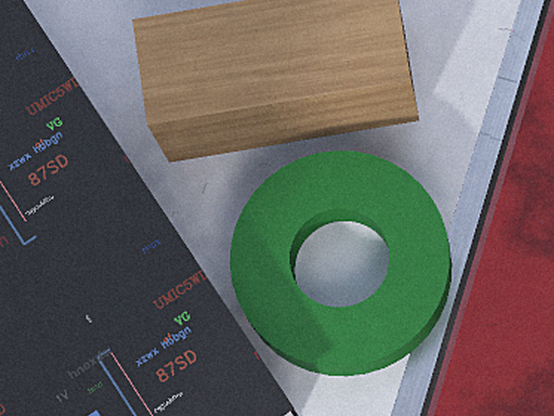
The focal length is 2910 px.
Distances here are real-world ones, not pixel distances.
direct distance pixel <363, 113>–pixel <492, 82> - 1.9 inches
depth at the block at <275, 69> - 35.7 inches
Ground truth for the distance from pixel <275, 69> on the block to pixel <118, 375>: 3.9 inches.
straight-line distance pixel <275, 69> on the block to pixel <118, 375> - 3.9 inches
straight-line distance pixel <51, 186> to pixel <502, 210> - 27.4 inches
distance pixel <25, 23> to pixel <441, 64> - 5 inches
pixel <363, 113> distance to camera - 34 inches
